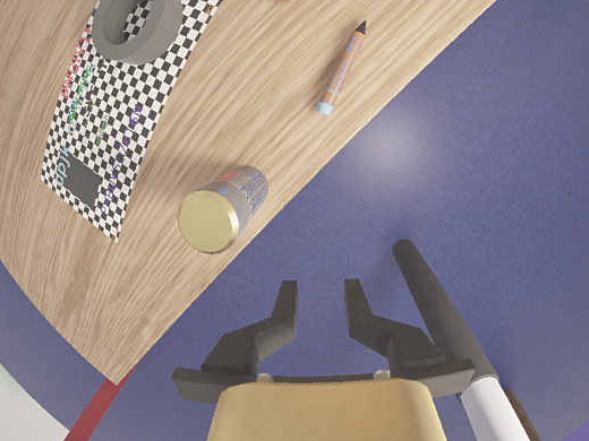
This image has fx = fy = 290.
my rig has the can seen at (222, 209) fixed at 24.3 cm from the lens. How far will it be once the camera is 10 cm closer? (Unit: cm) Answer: 14.3 cm
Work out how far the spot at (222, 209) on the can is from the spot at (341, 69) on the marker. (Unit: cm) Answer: ~21.7 cm
